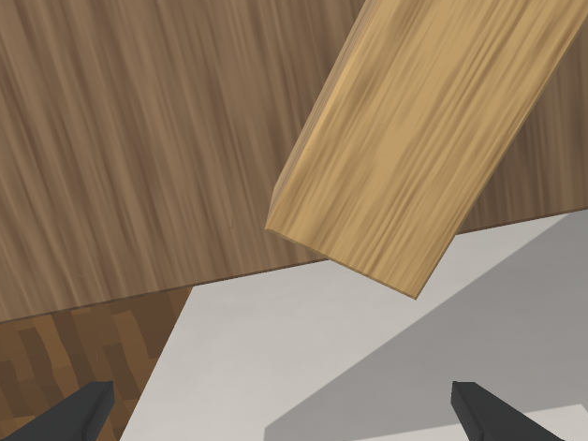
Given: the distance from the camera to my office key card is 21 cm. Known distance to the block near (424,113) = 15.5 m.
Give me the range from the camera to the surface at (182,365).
Roughly 51.2 cm.
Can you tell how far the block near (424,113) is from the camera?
About 15.5 cm, going by the photo. Is 15.5 m a typo?
